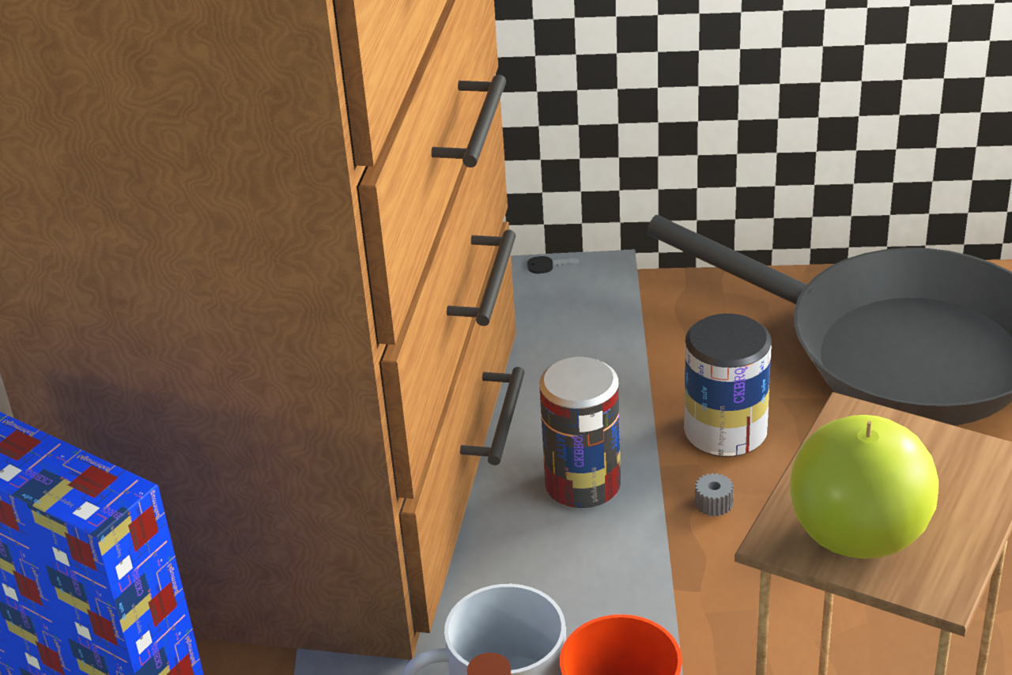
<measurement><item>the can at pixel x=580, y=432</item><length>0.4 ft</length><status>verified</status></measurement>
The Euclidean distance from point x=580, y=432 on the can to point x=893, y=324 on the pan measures 1.2 ft.
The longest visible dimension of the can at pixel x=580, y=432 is 0.4 ft.
